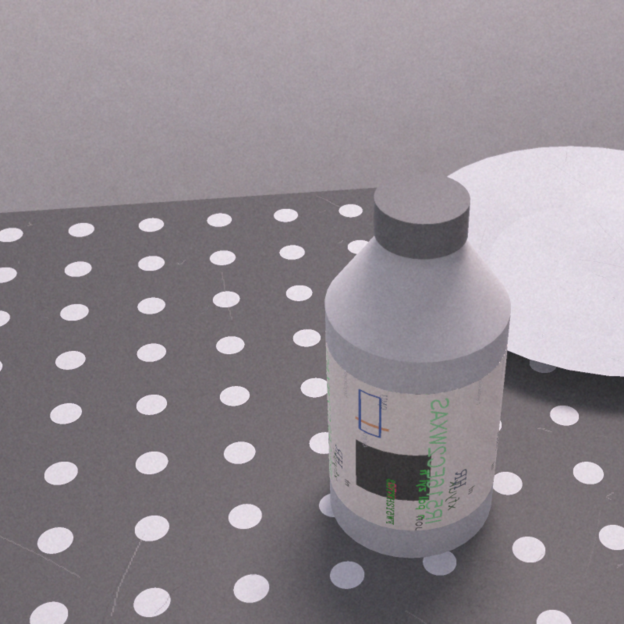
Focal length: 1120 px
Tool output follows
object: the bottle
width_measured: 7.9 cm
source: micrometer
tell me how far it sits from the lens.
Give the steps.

Real size = 7.9 cm (from the question)
Opposite edges: (326, 366), (505, 363)
Size in pixels = sqrt((505 - 326)^2 + (366 - 363)^2) = 179 px
Depth = focal length * real size / size in pixels = 1120 * 7.9 / 179 = 49.4 cm
